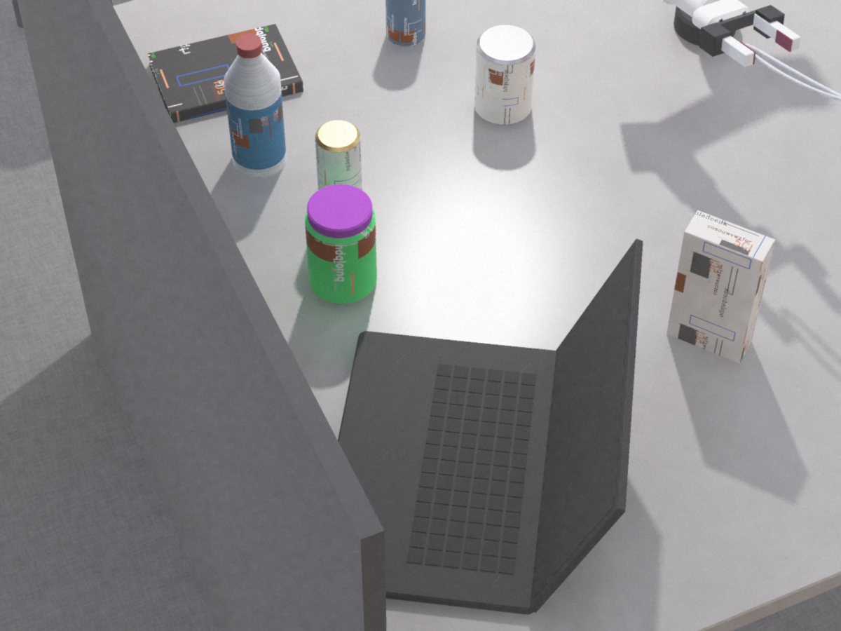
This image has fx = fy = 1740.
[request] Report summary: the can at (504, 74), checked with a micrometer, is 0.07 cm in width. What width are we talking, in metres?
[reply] It looks closer to 0.07 m, so I'd double-check that 0.07 cm.
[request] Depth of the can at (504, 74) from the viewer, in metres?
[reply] 2.16 m
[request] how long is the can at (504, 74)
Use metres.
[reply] 0.12 m
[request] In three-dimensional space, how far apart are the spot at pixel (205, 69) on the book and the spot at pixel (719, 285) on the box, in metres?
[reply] 0.77 m
